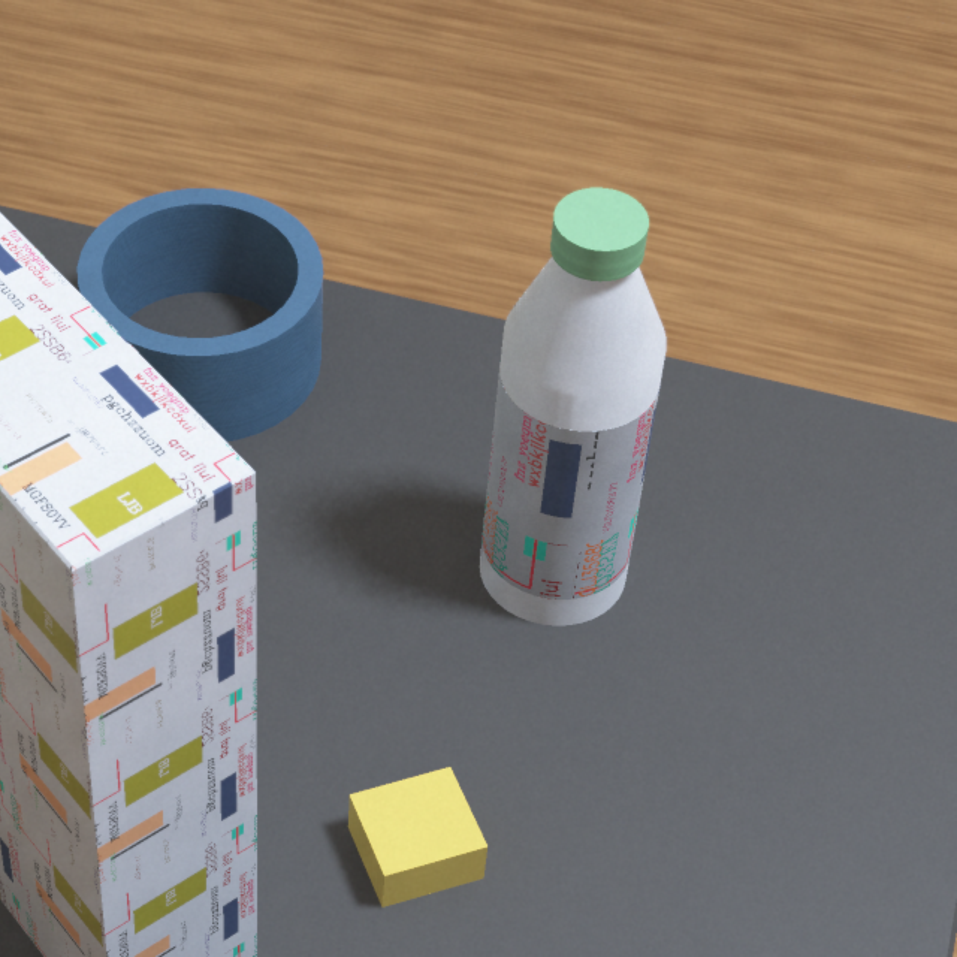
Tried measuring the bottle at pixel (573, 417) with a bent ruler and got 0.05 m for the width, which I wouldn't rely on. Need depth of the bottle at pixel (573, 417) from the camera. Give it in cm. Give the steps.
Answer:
Actual span ≈ 5.3 cm
Edge pixels: (497, 396), (654, 416)
Span in pixels = √((654 - 497)² + (416 - 396)²) = 158 px
Focal length ≈ 2410 px
Depth = focal length × actual span / span in pixels = 2410 × 5.3 / 158 = 80.8 cm
